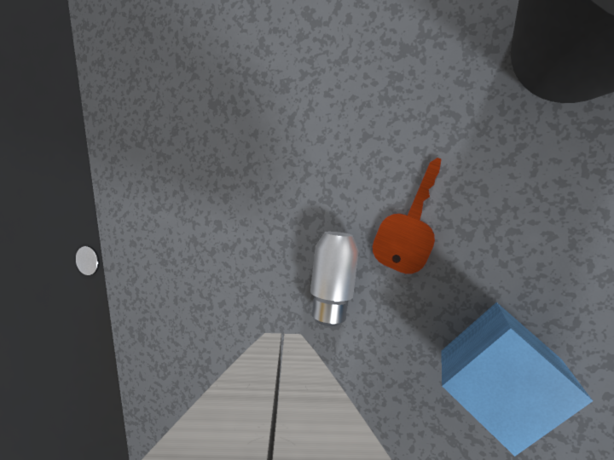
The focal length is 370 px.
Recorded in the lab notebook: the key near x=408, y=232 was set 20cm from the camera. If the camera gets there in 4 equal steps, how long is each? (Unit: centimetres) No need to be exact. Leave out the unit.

5

